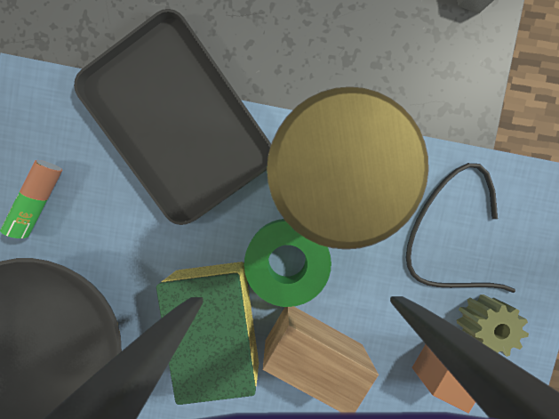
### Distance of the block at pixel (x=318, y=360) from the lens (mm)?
About 195 millimetres

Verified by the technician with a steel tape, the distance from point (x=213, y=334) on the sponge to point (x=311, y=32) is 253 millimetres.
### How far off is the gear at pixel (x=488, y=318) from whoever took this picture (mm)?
About 210 millimetres

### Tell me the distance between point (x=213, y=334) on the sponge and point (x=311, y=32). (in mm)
253 millimetres

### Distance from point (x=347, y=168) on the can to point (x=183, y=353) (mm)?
About 185 millimetres

